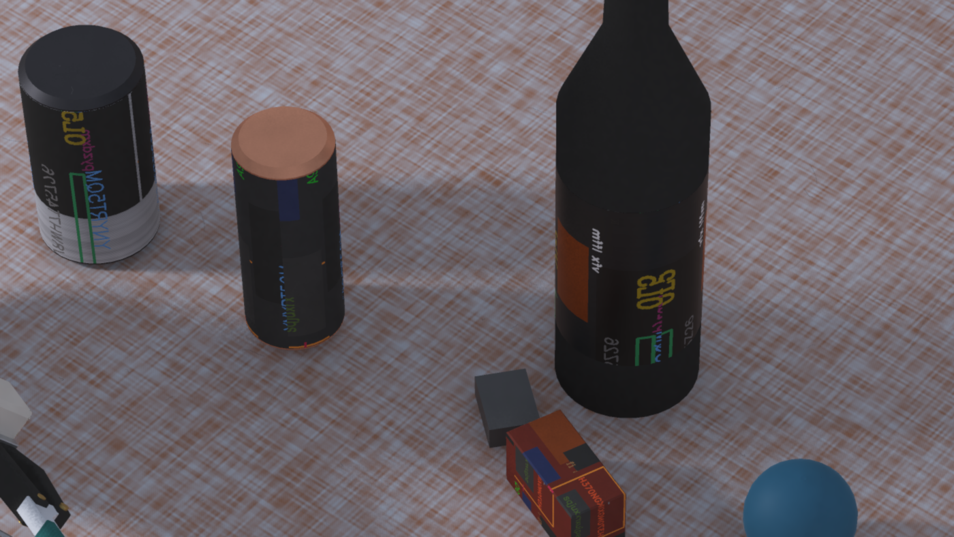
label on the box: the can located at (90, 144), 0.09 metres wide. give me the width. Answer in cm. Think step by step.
Real span ≈ 9.0 cm, as given
There's nothing to calculate: the width is 9.0 cm.
